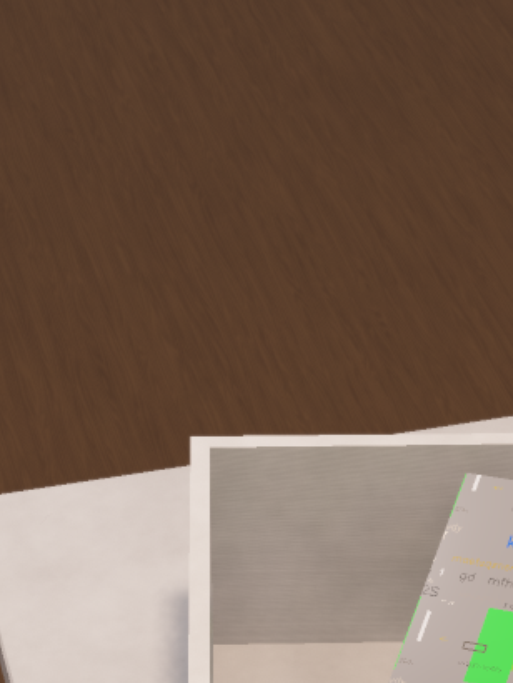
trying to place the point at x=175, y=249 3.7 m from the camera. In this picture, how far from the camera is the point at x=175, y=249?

3.89 m

